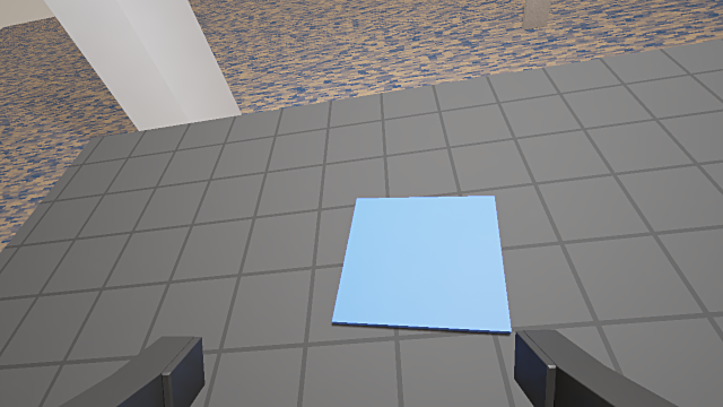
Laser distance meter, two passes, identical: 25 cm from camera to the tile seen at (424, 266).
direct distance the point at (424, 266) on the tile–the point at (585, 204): 12 cm
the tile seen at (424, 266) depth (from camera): 25 cm
